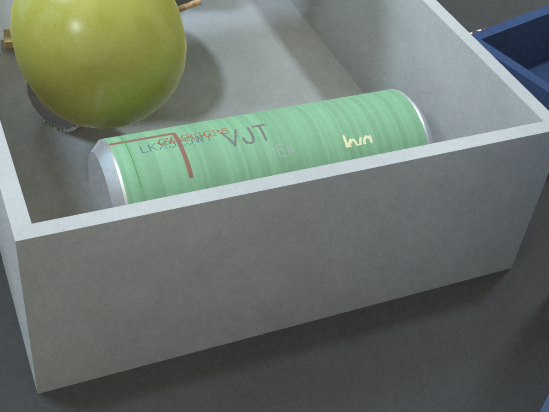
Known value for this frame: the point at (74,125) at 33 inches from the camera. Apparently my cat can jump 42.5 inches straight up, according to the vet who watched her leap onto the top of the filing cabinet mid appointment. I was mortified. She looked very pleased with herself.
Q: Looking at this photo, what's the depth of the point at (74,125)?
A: 33 inches
